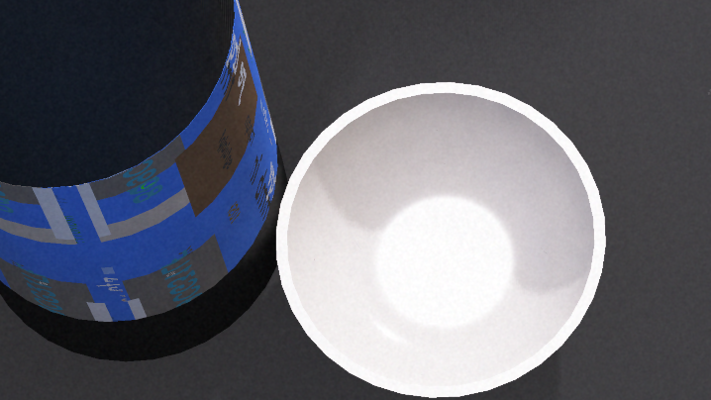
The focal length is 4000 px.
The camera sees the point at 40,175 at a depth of 952 millimetres.
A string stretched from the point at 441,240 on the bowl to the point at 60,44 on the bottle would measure 247 millimetres.
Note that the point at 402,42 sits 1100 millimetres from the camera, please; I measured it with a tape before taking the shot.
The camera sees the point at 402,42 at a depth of 1100 millimetres.
